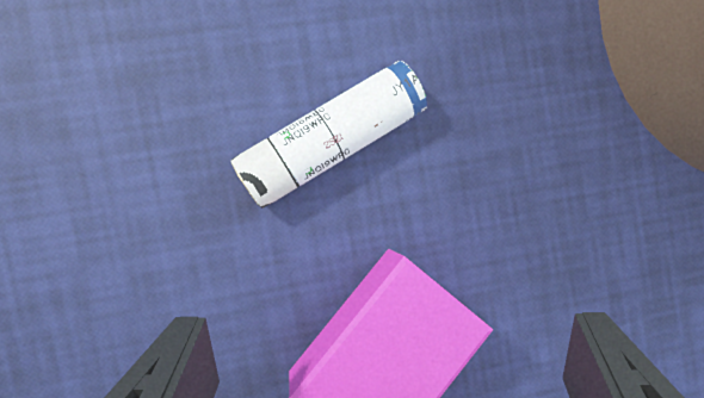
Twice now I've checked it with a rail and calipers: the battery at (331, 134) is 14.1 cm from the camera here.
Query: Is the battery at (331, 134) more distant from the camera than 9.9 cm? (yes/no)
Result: Yes.
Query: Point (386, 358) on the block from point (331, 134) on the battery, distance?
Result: 5.5 cm.
